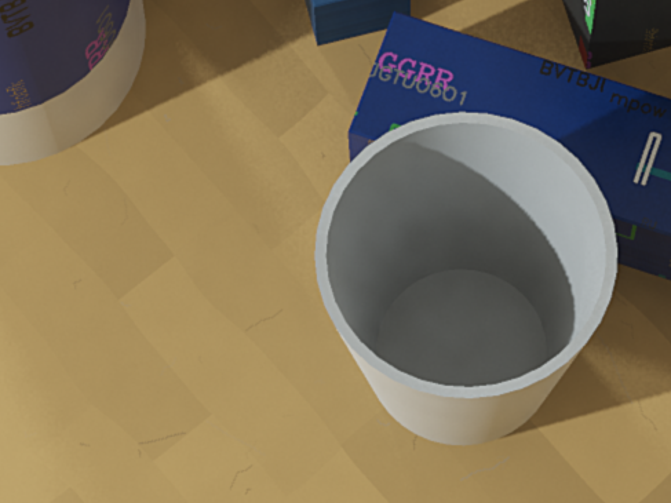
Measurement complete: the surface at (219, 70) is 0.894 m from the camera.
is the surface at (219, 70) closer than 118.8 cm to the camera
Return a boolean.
True

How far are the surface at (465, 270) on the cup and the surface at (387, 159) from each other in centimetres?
It comes to 8.7 cm.

